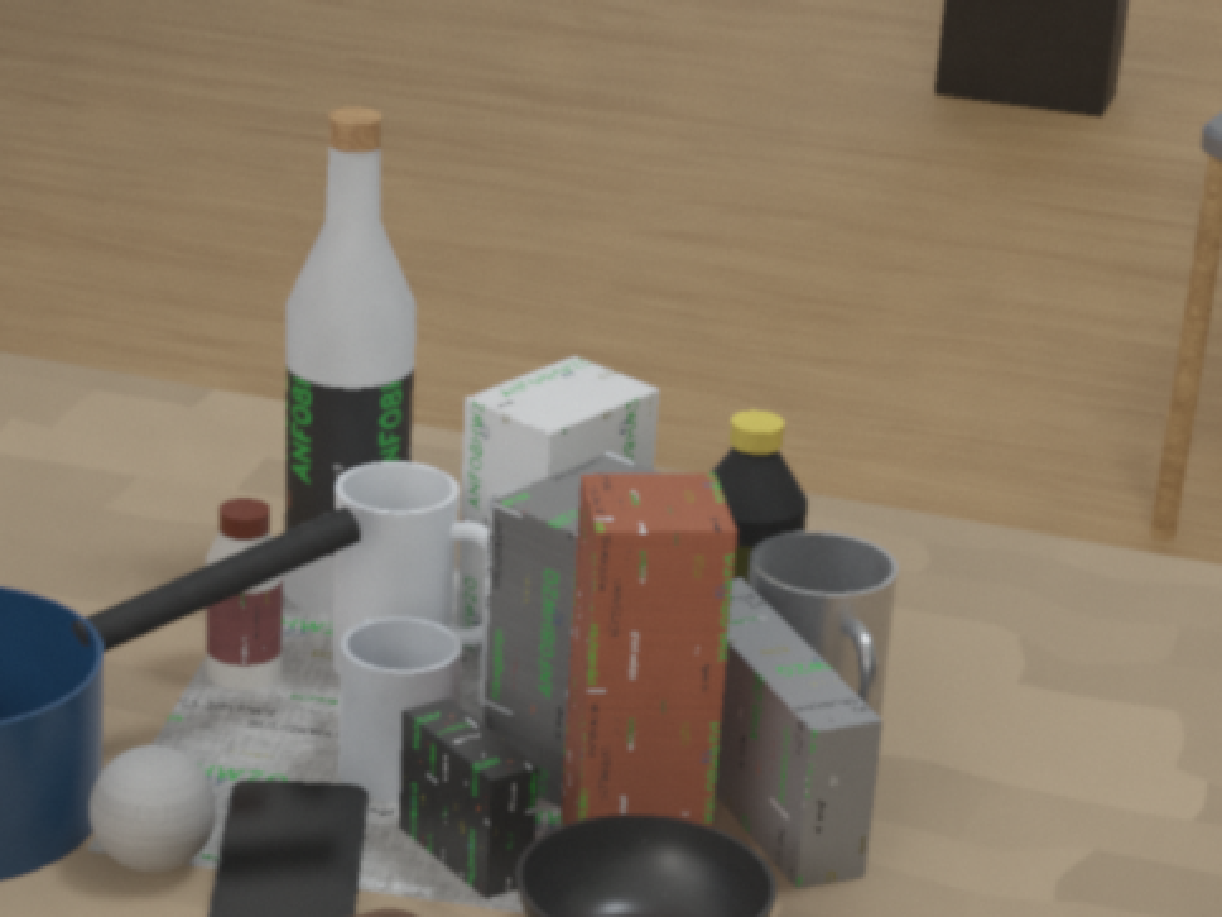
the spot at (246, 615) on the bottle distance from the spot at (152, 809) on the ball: 0.23 m
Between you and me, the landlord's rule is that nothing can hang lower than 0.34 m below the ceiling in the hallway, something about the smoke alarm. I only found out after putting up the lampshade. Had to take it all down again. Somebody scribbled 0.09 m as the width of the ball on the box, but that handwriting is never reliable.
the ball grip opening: 0.06 m
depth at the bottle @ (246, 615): 1.9 m
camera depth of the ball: 1.71 m
